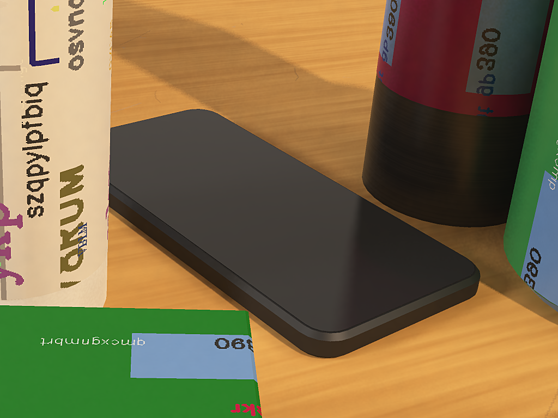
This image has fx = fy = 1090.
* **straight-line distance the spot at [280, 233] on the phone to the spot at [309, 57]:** 18 centimetres.
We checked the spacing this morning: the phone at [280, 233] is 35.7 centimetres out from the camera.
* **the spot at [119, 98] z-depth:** 46.7 centimetres.
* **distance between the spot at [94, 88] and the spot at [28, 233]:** 4.2 centimetres.
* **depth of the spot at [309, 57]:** 53.3 centimetres.
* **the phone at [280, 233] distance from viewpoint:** 35.7 centimetres.
